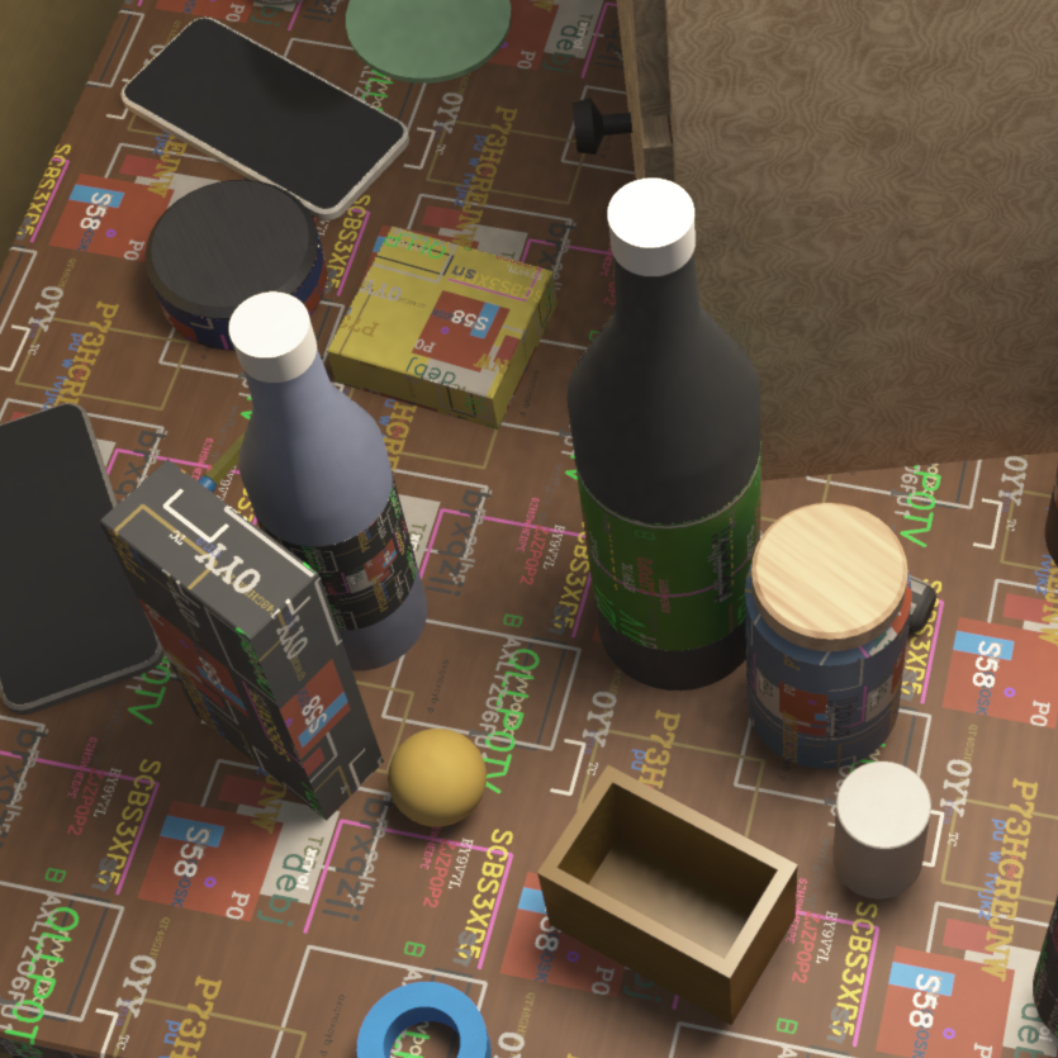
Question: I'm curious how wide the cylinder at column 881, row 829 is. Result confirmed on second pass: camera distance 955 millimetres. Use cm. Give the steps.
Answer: Depth ≈ 95.5 cm (as stated)
Opposite edges: (835, 827), (926, 833)
Span in pixels = √((926 - 835)² + (833 - 827)²) = 91 px
Focal length ≈ 2310 px
Physical span = depth × span in pixels / focal length = 95.5 × 91 / 2310 = 3.8 cm
